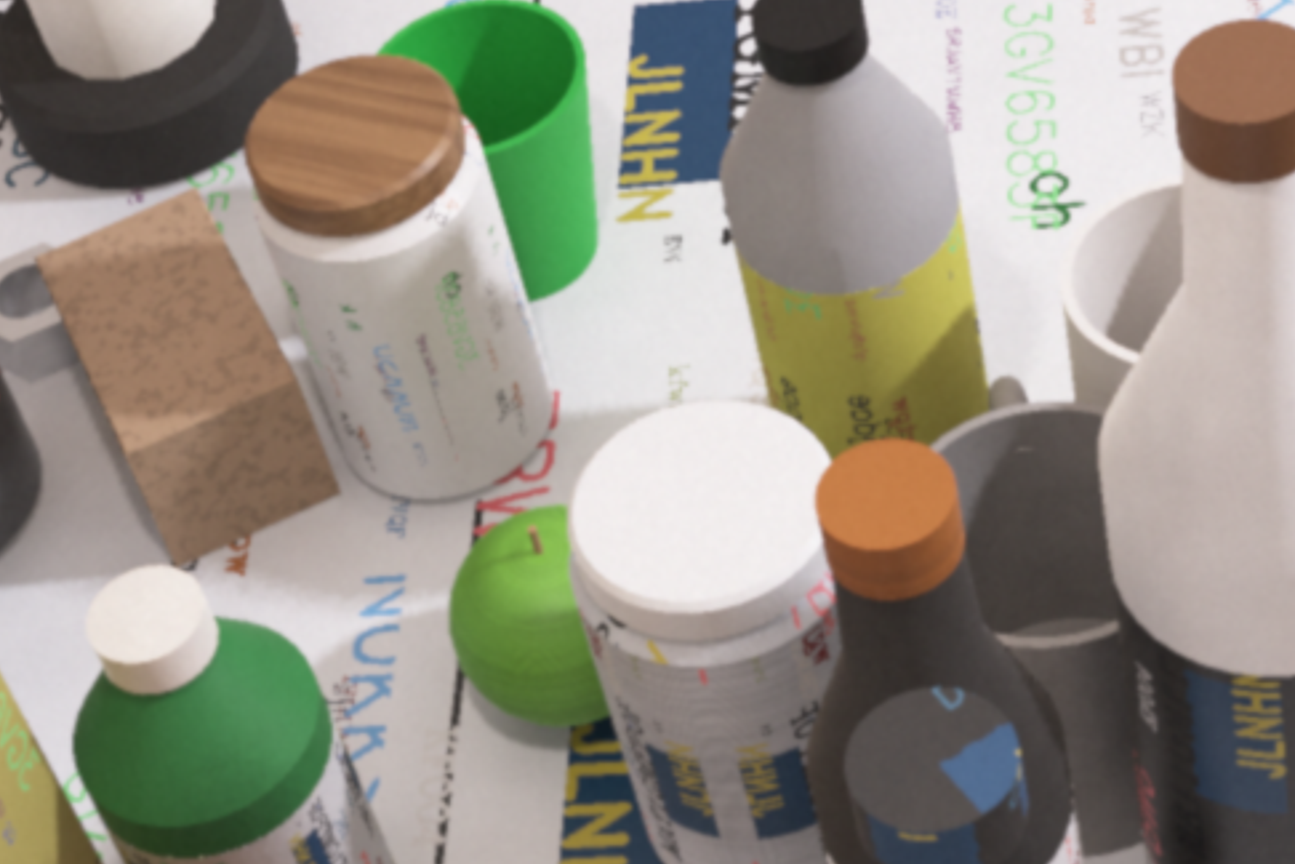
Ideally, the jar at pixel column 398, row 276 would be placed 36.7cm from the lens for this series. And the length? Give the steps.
Distance ~ 99.6 cm
Endpoints: (328, 62), (470, 489)
Apparent span = sqrt((470 - 328)**2 + (489 - 62)**2) = 450 px
Focal length ~ 3360 px
True span = distance * apparent span / focal length = 99.6 * 450 / 3360 = 13.3 cm
